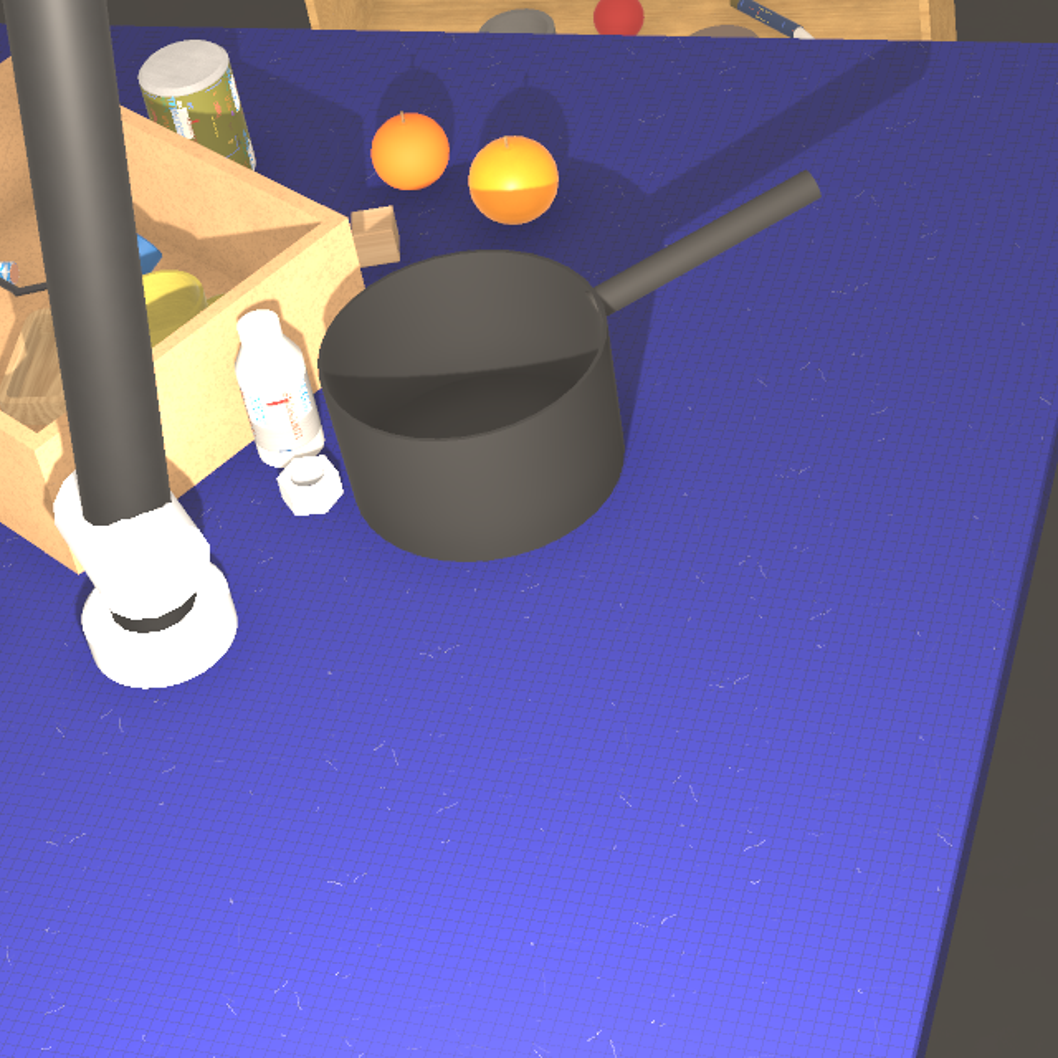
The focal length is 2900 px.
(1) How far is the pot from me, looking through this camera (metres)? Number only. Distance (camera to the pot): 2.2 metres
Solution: 2.2
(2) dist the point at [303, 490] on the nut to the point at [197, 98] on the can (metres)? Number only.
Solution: 0.42
